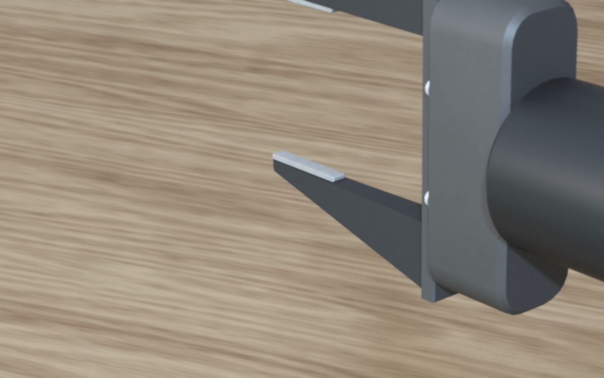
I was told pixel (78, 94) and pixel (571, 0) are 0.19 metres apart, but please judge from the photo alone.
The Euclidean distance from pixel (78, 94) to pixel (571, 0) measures 0.598 metres.
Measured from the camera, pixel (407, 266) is 0.54 metres away.
